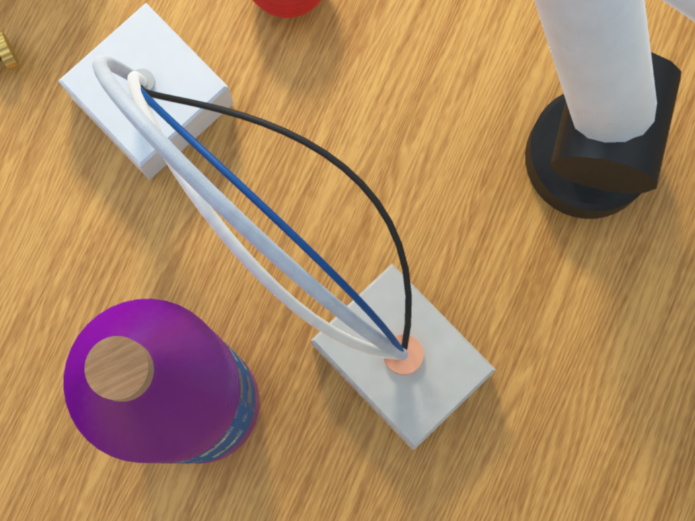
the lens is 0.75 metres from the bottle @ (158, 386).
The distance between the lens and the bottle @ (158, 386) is 0.75 metres.
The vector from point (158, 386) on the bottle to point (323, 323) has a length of 0.221 metres.
